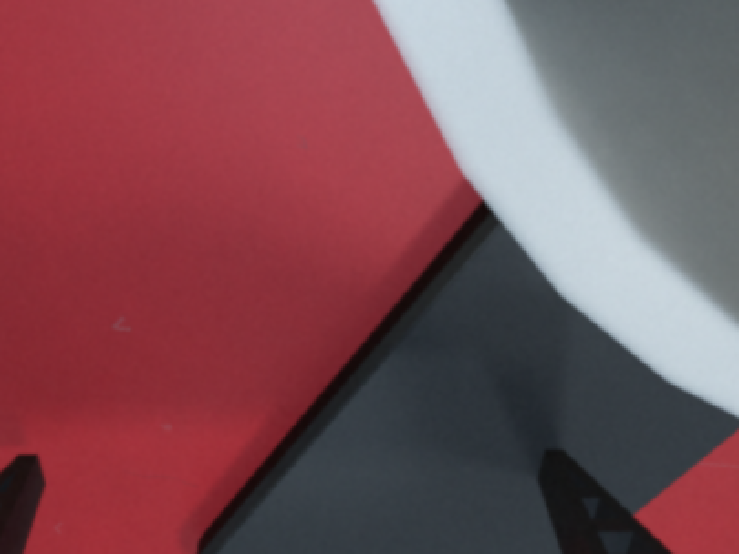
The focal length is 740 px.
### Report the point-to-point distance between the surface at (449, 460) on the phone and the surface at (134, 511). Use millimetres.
Roughly 67 mm.

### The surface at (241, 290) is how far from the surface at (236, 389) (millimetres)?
My estimate is 22 mm.

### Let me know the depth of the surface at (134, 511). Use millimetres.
It's about 152 mm away.

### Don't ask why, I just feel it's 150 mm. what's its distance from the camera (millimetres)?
It's 152 mm away.

